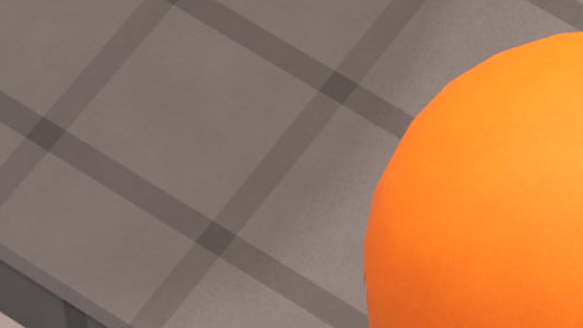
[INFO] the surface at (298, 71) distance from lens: 57 centimetres.
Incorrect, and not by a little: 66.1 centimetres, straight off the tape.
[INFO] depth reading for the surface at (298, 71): 66.1 centimetres.
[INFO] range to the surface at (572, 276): 54.1 centimetres.
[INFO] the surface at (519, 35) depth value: 66.4 centimetres.
